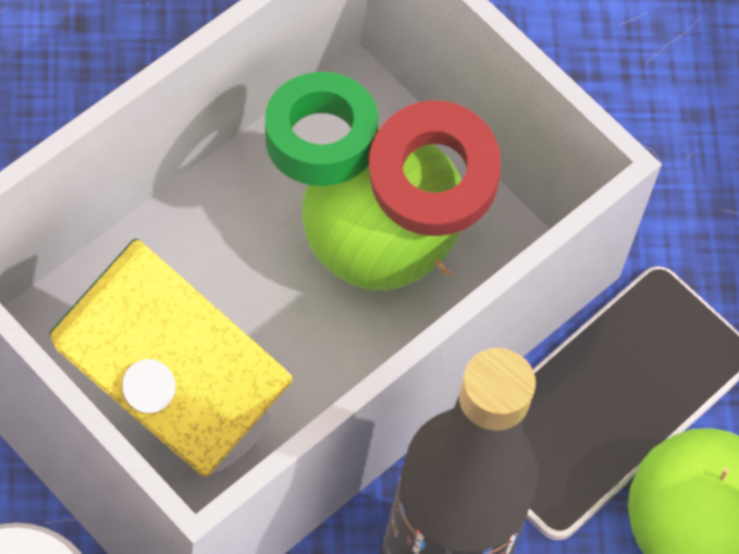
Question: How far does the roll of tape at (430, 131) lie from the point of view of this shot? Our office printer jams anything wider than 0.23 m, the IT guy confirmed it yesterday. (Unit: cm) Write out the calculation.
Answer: Real span: about 6.3 cm
Edges: (370, 168), (500, 168)
Apparent span = 500 - 370 = 130 px
Focal length: about 2810 px
Distance = focal length * real span / apparent span = 2810 * 6.3 / 130 = 136.2 cm
